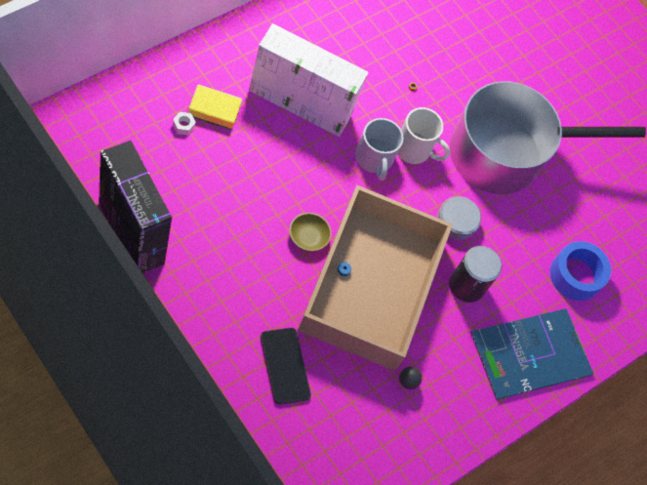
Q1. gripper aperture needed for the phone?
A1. 7cm

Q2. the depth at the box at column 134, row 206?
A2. 209cm

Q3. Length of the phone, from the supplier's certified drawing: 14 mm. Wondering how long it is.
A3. I think there's been a mix-up: it looks like 14cm, not 14 mm.

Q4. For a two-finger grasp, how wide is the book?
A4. 14cm

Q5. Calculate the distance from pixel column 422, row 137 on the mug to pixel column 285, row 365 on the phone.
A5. 59cm

